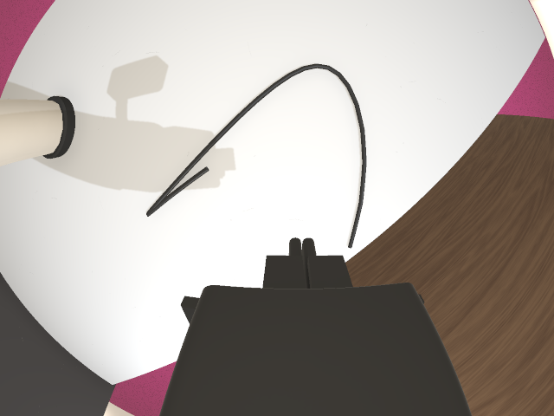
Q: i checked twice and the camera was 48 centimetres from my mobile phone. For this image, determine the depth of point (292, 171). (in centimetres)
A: 24
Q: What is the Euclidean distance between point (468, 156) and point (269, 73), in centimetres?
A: 95.2
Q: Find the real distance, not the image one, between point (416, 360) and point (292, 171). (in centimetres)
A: 21.8
